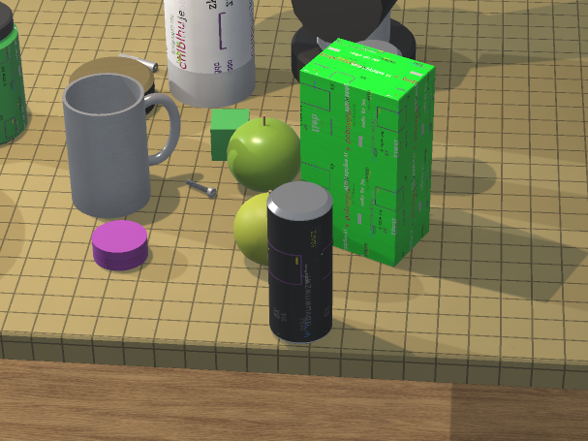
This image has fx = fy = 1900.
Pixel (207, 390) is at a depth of 2.47 m.
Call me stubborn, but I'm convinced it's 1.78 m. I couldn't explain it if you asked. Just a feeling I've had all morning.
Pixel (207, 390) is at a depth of 2.47 m.
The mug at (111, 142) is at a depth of 1.69 m.
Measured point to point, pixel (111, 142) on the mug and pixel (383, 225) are 0.25 m apart.
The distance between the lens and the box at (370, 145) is 1.61 m.
